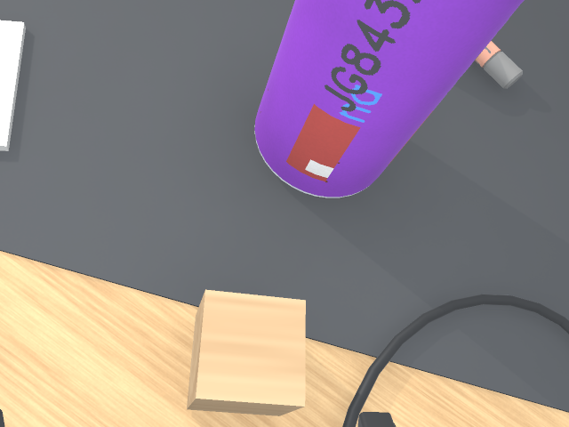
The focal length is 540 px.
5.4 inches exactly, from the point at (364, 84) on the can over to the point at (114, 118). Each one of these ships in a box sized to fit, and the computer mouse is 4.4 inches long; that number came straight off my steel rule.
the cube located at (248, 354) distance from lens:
7.9 inches
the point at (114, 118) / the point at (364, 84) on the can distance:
5.4 inches
